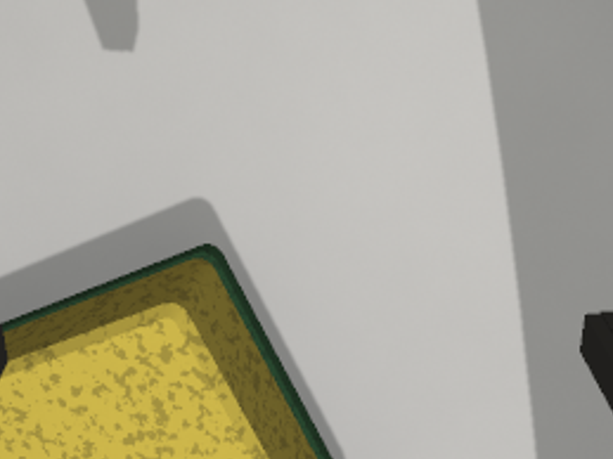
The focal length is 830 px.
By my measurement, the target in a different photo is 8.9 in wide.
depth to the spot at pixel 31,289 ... 7.5 in
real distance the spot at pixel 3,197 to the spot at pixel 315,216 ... 2.7 in
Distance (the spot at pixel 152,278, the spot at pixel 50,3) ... 2.3 in
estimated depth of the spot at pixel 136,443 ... 6.5 in
